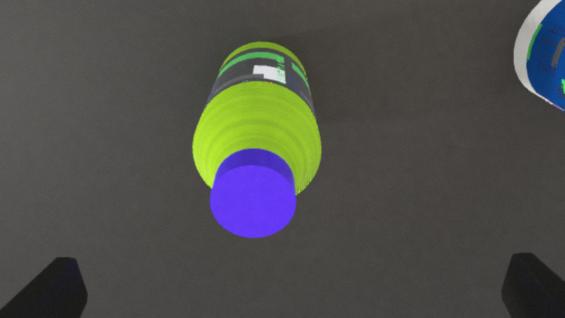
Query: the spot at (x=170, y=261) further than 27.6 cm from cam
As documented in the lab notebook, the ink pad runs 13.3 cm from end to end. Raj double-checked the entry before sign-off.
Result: Yes.
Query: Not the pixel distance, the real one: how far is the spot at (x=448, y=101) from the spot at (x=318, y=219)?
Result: 11.9 cm.
